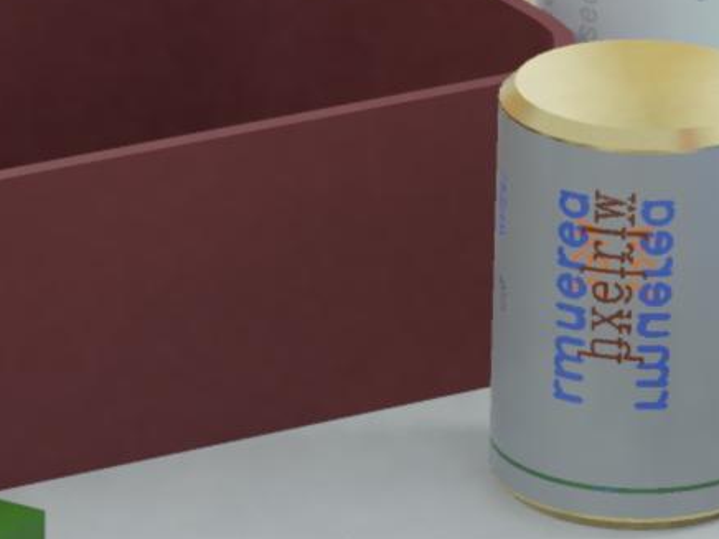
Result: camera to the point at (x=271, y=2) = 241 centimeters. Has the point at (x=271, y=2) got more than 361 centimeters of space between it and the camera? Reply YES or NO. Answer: NO
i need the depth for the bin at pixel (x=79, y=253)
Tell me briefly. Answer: It's 221 centimeters away.
